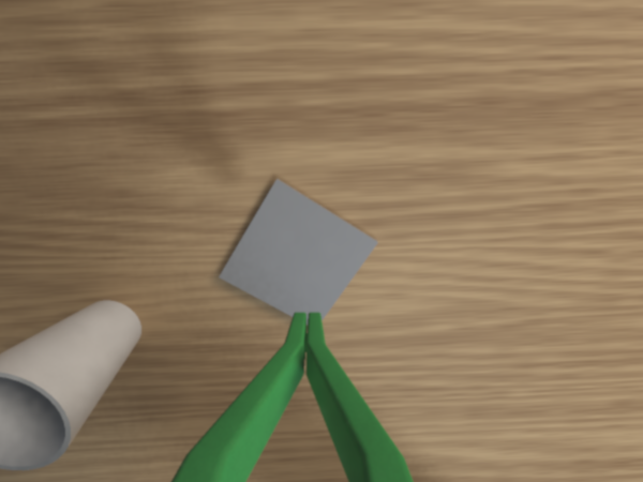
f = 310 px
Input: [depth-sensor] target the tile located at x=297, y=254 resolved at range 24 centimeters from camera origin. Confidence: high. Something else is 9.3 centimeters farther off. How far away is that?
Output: 33.3 centimeters
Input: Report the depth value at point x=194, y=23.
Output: 19.7 centimeters
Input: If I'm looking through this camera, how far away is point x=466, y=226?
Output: 24.4 centimeters
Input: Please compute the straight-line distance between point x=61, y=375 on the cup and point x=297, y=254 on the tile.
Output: 15.8 centimeters
